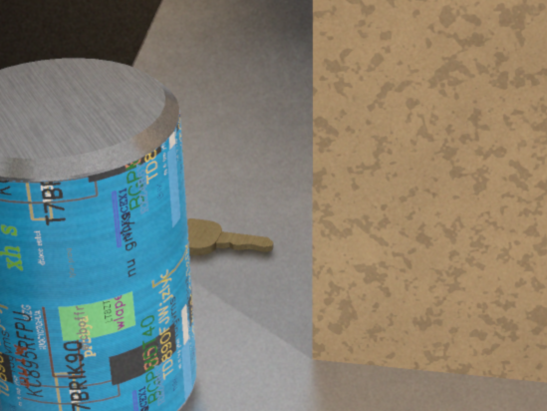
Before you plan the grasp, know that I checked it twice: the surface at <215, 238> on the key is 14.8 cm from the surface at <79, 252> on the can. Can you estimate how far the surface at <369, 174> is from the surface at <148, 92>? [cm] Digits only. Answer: 7.5
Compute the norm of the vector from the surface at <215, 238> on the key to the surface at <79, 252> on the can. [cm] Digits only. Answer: 14.8
